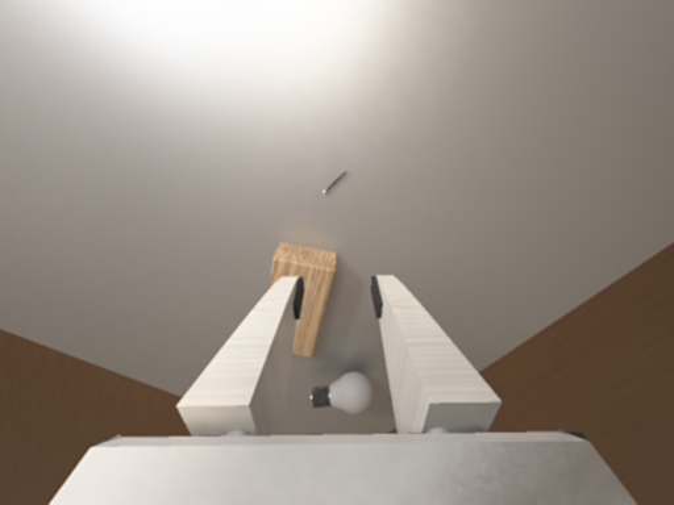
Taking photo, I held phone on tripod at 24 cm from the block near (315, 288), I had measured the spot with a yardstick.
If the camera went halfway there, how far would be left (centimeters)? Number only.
12
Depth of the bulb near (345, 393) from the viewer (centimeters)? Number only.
31
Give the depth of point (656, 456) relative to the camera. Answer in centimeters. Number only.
163.6
